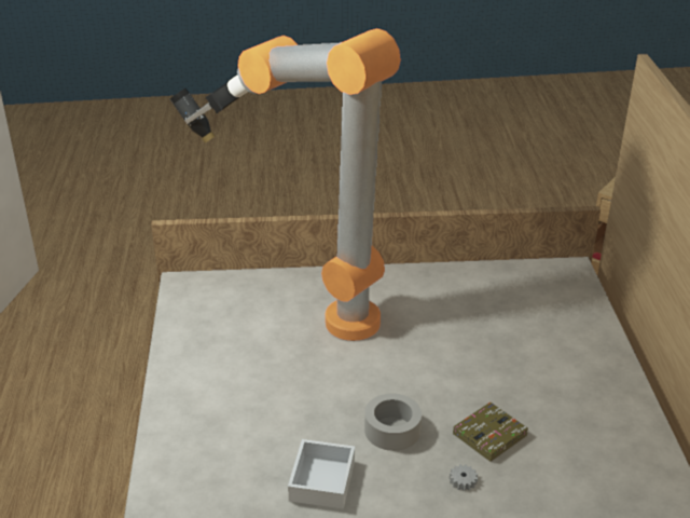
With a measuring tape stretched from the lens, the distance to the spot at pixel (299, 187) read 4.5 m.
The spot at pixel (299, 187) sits 4.5 m from the camera.
